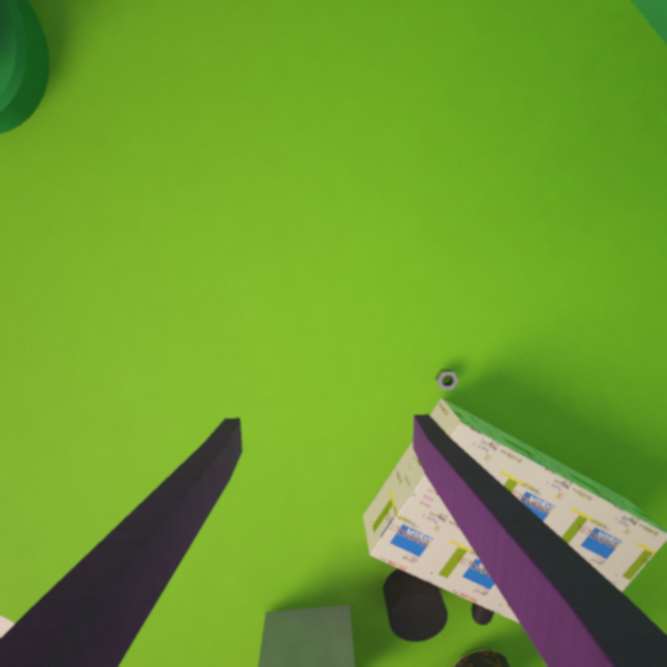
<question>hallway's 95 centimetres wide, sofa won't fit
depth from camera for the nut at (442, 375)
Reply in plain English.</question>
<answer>It's roughly 25.7 centimetres from the lens.</answer>
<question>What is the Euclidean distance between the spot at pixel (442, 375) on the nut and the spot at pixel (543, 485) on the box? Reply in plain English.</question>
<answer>Around 9.4 centimetres, point to point.</answer>
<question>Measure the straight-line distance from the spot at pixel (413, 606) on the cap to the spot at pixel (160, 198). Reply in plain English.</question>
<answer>I get 33.4 centimetres.</answer>
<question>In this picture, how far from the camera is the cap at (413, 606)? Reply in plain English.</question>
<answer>Its depth is about 27.6 centimetres.</answer>
